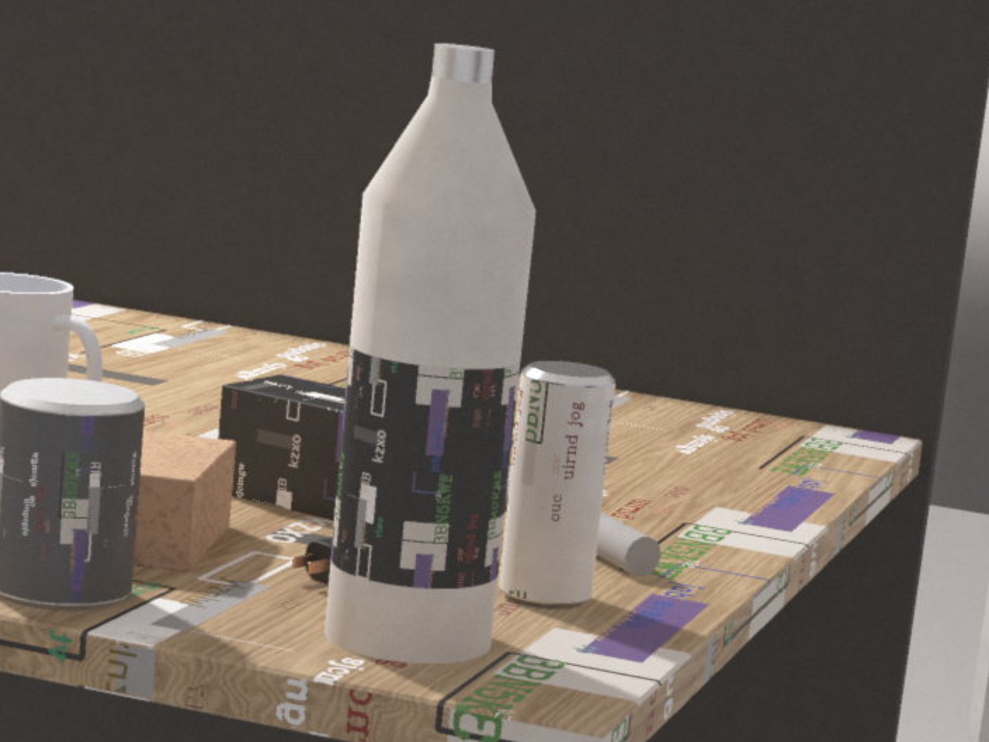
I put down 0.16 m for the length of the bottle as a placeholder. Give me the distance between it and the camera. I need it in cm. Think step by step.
True span ≈ 31.4 cm
Opposite edges: (408, 662), (463, 45)
Span in pixels = √((463 − 408)² + (662 − 45)²) = 619 px
Focal length ≈ 2600 px
Depth = focal length × true span ÷ span in pixels = 2600 × 31.4 ÷ 619 = 131.9 cm
